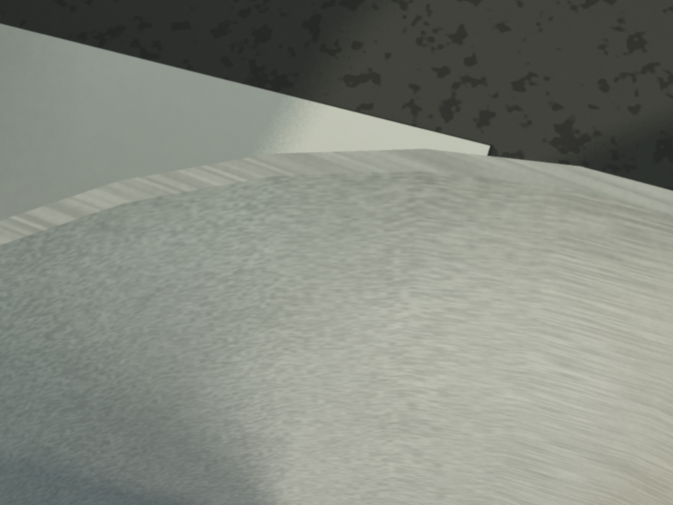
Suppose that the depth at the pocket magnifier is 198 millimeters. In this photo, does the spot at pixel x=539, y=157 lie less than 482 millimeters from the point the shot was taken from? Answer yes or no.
Yes.
